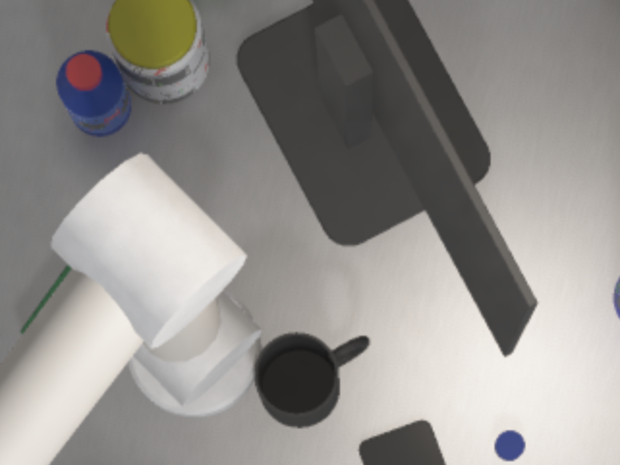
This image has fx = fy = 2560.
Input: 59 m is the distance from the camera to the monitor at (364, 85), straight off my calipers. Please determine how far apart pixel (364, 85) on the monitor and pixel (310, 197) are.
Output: 0.25 m
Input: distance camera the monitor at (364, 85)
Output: 59 m can't be right. It looks like about 2.13 m.
